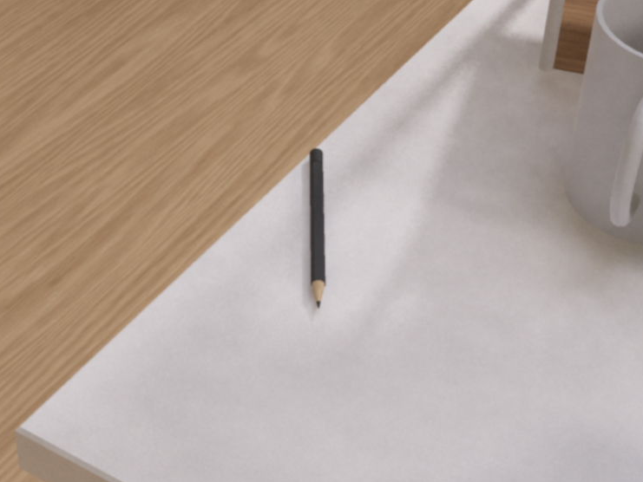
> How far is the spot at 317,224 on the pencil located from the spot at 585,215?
about 14.8 centimeters
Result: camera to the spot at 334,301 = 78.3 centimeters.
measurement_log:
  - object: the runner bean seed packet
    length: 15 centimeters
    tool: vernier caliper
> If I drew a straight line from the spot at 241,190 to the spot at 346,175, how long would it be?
about 123.4 centimeters
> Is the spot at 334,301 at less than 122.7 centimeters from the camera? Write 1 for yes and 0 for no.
1
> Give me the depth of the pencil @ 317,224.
about 81.8 centimeters
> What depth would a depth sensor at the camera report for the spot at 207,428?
about 71.3 centimeters
